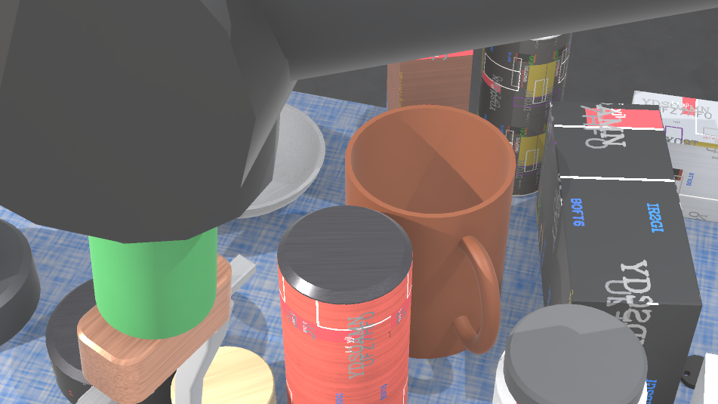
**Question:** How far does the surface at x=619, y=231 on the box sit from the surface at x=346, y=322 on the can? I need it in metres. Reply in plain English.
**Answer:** The segment joining the surface at x=346, y=322 on the can and the surface at x=619, y=231 on the box has a length of 0.163 metres.

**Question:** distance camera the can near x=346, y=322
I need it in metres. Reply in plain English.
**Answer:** The distance from the camera to the can near x=346, y=322 is 0.552 metres.

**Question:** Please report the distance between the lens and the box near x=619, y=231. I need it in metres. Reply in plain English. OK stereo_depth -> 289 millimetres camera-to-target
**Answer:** Along the camera's viewing axis, the box near x=619, y=231 is 0.289 metres out.

